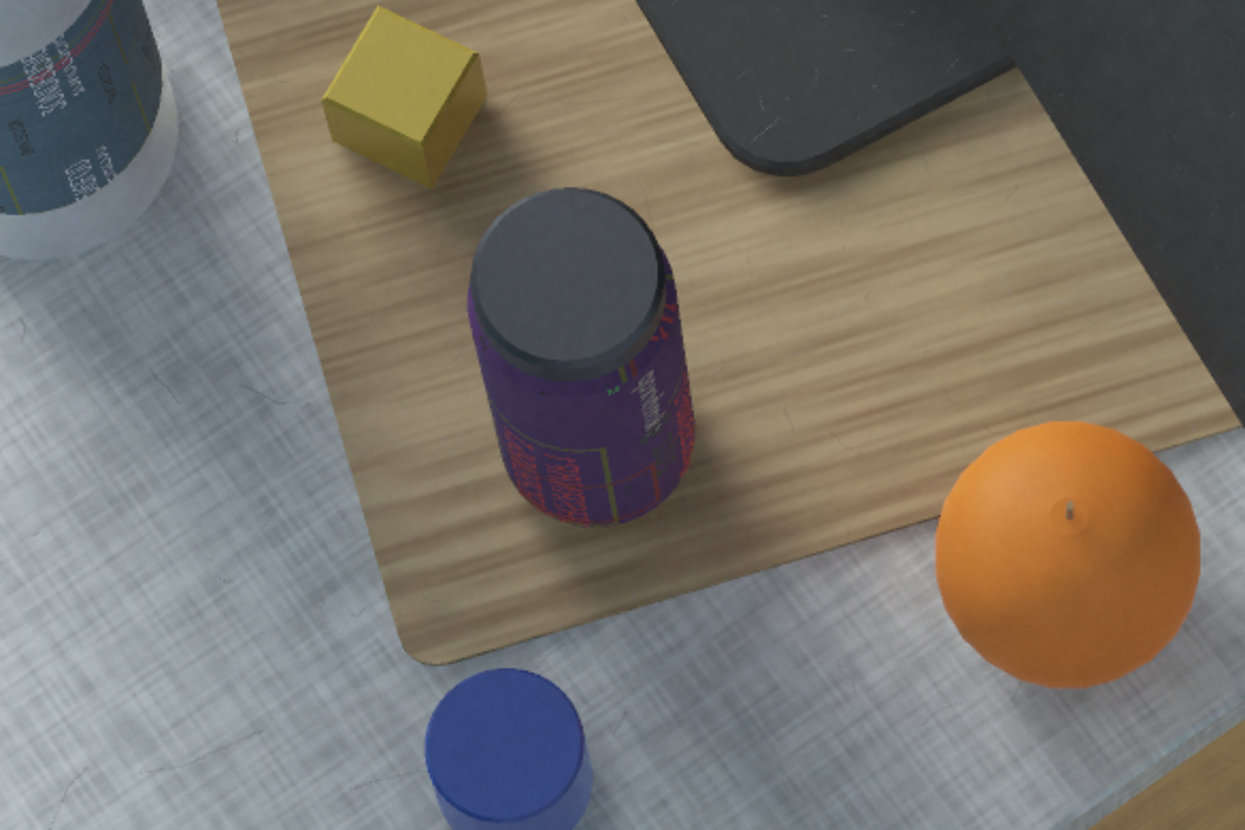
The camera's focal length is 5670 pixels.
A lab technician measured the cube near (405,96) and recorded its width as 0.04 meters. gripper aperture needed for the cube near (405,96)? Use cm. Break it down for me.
Actual size ≈ 4.0 cm, as given
Answer: 4.0 cm
